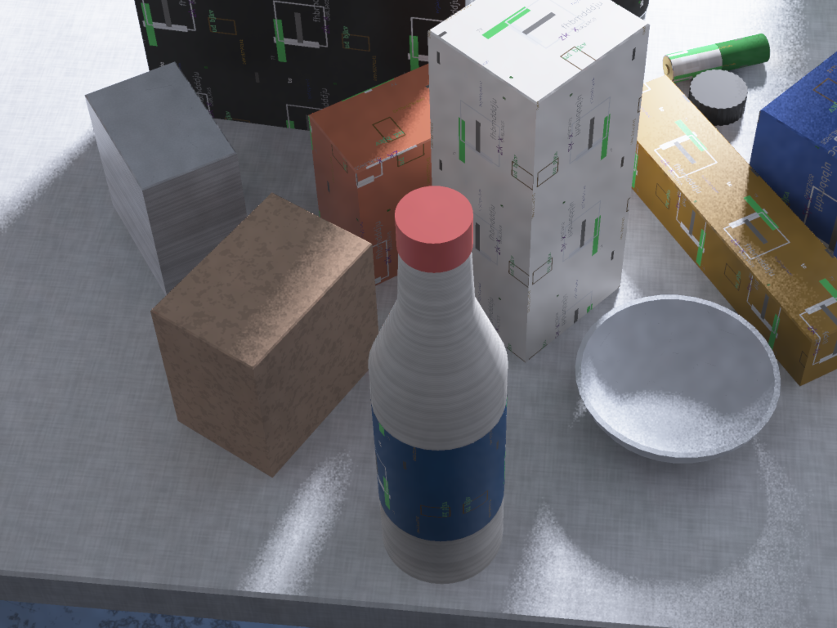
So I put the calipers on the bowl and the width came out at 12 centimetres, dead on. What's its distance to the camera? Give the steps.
Physical size ≈ 12.0 cm (your figure)
Edges: (576, 379), (780, 379)
Size in pixels = 780 − 576 = 204 px
Focal length ≈ 1560 px
Depth = focal length × physical size / size in pixels = 1560 × 12.0 / 204 = 91.8 cm
